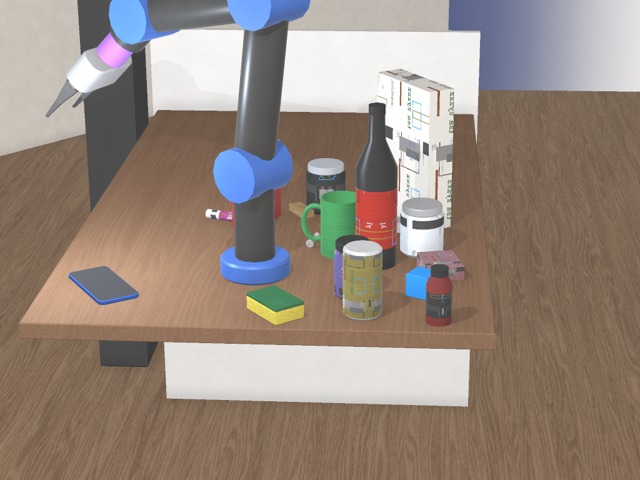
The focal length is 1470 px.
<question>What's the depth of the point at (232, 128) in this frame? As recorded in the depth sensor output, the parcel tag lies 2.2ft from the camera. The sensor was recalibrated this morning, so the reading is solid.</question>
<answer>11.7ft</answer>
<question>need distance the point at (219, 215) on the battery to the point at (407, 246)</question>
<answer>1.4ft</answer>
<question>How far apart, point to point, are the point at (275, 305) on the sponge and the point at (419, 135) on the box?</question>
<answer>1.8ft</answer>
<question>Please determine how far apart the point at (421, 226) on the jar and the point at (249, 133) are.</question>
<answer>1.3ft</answer>
